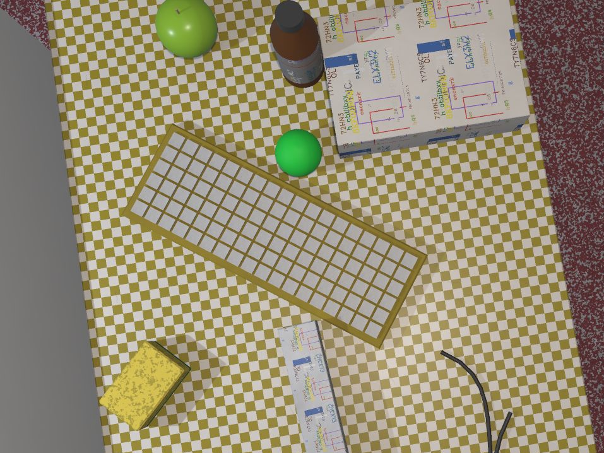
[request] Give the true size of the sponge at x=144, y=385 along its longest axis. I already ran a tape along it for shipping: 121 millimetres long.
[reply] 121 millimetres.
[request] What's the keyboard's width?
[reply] ~164 millimetres.
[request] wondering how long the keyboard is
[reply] ~454 millimetres.
